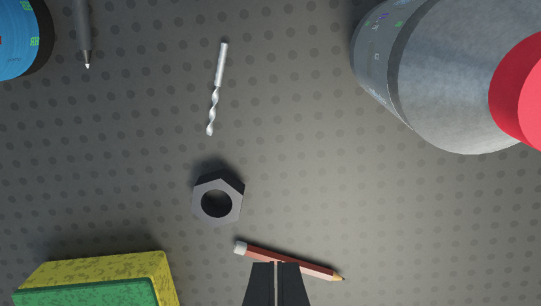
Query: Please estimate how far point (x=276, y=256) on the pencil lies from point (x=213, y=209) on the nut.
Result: about 58 mm
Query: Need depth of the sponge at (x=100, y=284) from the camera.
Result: about 238 mm
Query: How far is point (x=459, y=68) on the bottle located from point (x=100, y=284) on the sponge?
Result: about 241 mm
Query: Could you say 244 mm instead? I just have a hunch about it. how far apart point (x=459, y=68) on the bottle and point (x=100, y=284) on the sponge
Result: about 241 mm
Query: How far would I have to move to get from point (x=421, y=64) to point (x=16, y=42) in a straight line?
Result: about 196 mm
